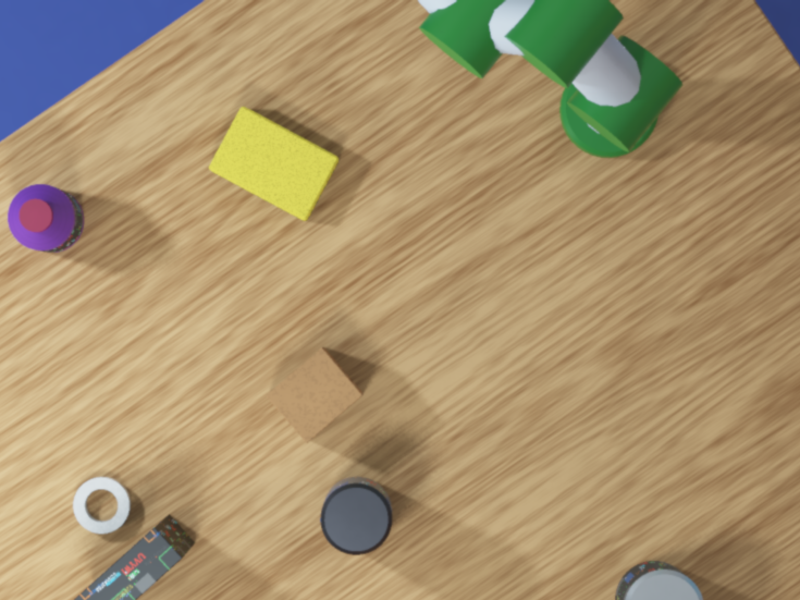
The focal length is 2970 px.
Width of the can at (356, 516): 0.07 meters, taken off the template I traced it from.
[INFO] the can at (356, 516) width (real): 0.07 meters
